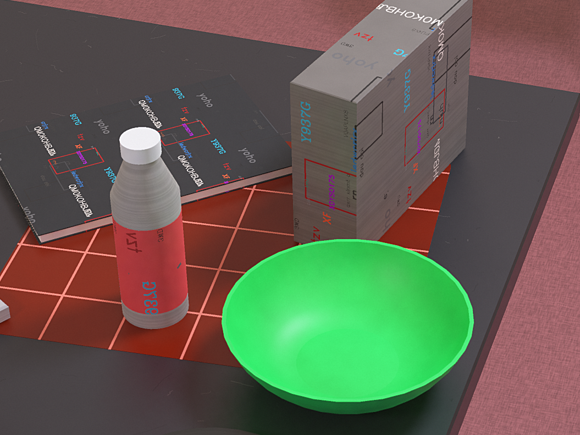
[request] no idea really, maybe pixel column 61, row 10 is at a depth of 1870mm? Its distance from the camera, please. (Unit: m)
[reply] ~1.69 metres
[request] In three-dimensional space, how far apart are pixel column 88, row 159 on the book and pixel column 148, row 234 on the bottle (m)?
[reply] ~0.25 metres
